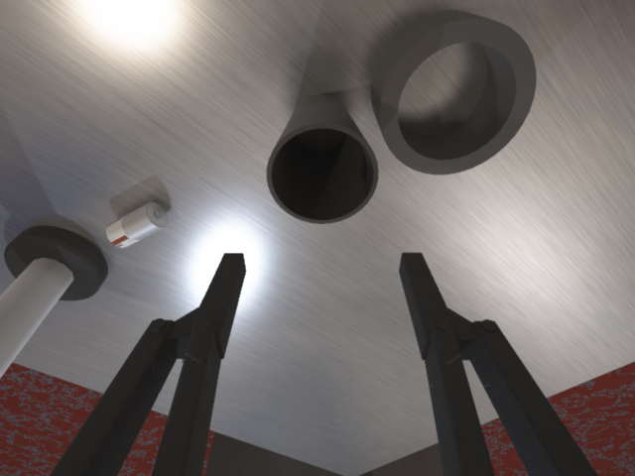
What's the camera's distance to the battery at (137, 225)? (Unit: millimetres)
319 mm
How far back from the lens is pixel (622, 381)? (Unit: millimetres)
1974 mm
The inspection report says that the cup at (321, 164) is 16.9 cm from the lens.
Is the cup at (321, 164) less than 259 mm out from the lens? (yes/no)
yes
